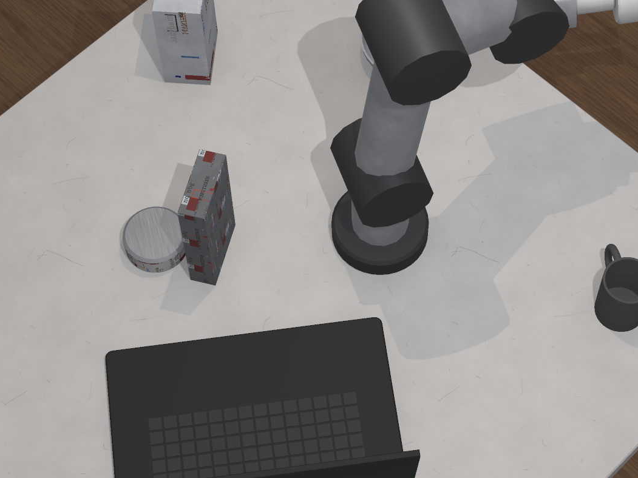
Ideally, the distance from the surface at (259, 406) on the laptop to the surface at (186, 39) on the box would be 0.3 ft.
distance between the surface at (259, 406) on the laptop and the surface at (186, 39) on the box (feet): 1.7
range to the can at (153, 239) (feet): 7.2
